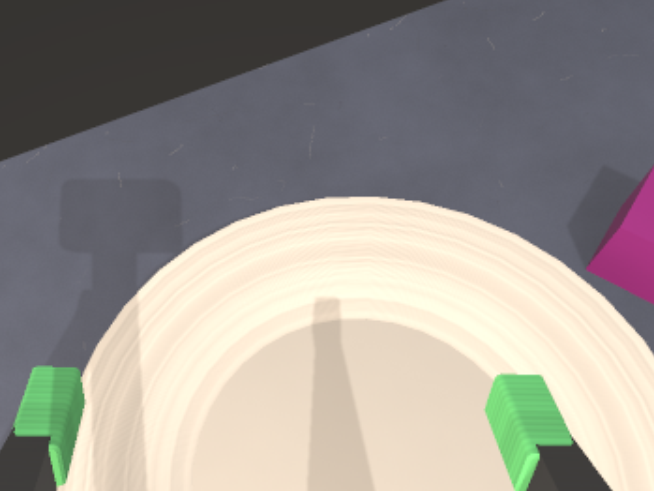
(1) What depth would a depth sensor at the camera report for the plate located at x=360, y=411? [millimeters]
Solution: 268 mm
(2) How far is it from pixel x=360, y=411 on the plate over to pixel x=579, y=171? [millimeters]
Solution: 148 mm
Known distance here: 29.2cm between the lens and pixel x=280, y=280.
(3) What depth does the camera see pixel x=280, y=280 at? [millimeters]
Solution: 292 mm
